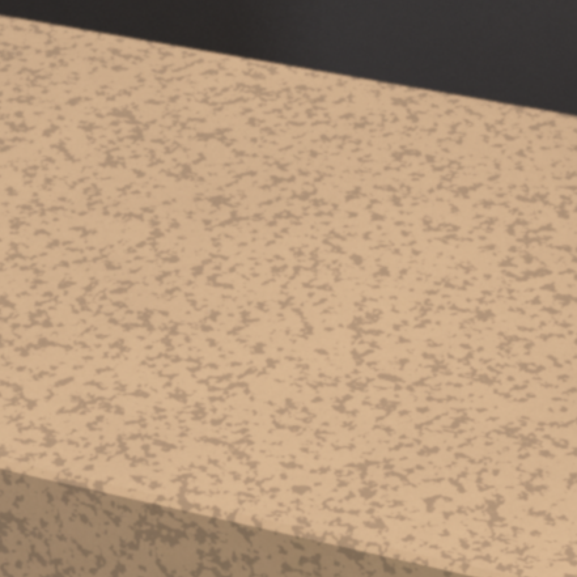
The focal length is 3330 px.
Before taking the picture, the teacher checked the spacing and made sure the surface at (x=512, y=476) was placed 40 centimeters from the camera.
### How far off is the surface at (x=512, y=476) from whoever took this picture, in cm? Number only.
40

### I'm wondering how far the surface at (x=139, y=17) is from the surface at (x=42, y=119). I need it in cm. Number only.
39.9

